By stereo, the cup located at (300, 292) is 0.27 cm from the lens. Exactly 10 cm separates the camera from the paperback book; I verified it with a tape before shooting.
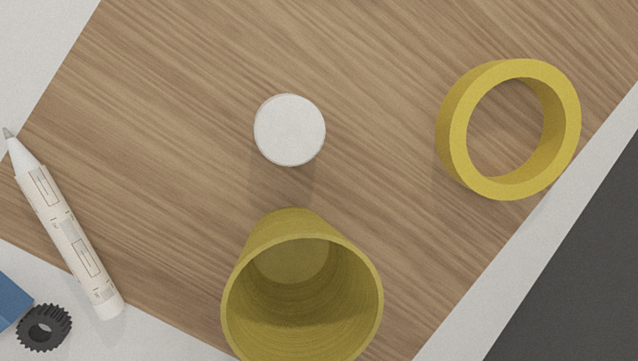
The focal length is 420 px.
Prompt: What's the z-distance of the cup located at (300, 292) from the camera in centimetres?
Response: It looks closer to 30.9 cm, so I'd double-check that 0.27 cm.

